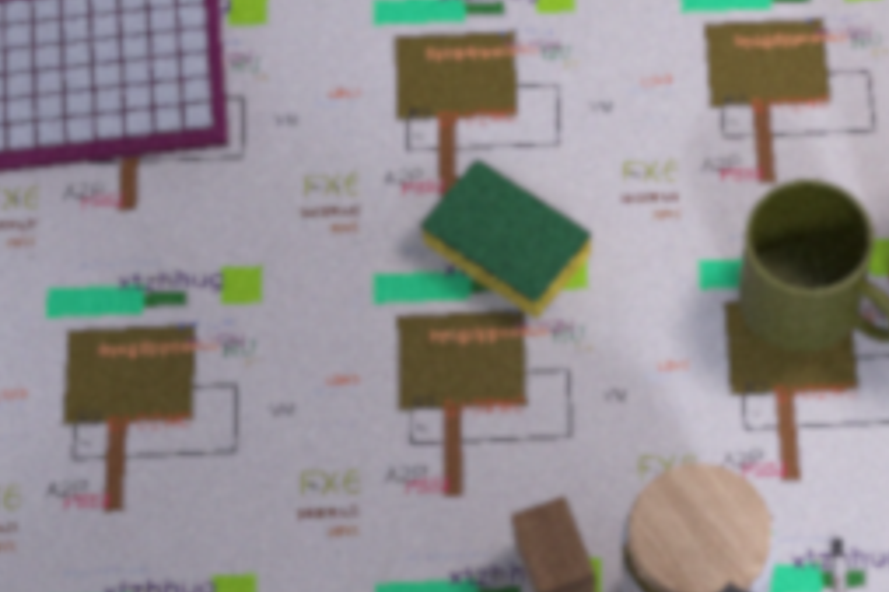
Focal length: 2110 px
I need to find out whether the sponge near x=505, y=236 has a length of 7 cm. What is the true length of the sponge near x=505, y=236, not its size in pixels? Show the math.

Distance ≈ 132.6 cm
Edges: (446, 197), (569, 278)
Apparent span = √((569 - 446)² + (278 - 197)²) = 147 px
Physical span = distance × apparent span / focal length = 132.6 × 147 / 2110 = 9.2 cm
